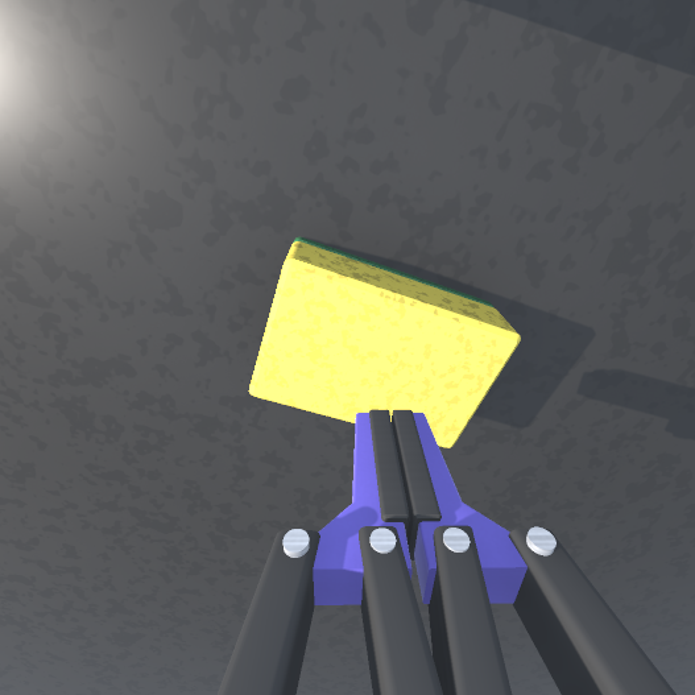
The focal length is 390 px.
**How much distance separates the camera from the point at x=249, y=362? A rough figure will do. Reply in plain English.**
It's roughly 0.18 m from the lens.

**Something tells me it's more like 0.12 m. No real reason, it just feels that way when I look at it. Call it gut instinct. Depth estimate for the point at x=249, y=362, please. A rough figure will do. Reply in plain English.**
Its depth is about 0.18 m.

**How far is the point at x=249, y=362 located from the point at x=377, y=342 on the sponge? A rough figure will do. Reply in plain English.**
0.07 m

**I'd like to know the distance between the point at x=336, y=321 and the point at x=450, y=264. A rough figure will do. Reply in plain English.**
About 0.06 m apart.

